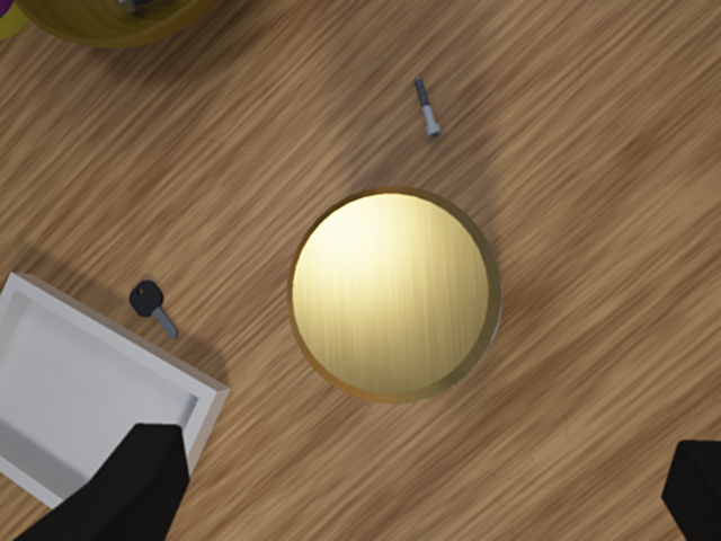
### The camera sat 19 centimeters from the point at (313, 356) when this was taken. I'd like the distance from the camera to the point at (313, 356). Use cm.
19 centimeters from the camera.

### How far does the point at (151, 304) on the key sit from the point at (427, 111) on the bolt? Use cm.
I get 20 centimeters.

